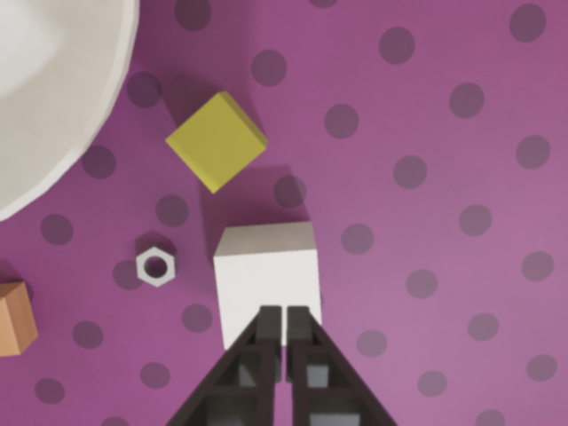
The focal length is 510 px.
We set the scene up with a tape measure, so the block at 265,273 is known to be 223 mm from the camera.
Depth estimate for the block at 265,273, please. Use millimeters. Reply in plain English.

The block at 265,273 sits 223 mm from the camera.

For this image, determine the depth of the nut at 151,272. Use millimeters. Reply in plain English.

The range from the camera to the nut at 151,272 is 265 mm.

